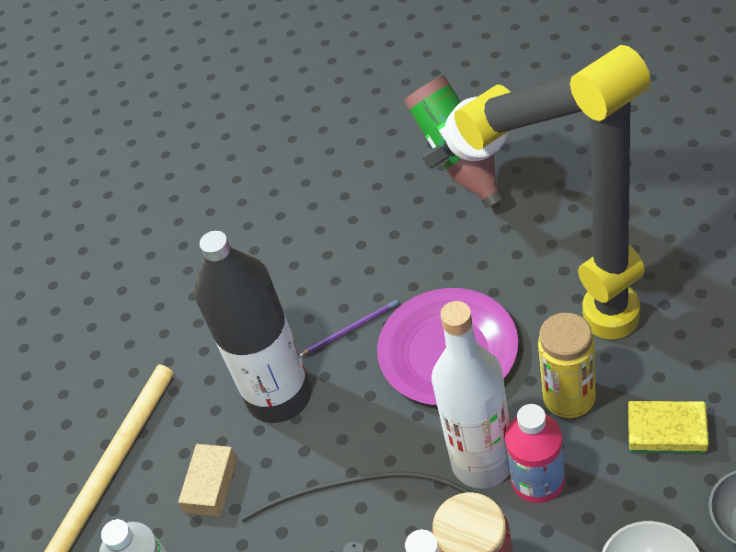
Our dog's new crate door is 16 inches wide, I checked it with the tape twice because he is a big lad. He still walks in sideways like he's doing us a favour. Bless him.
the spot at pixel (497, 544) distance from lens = 45.5 inches
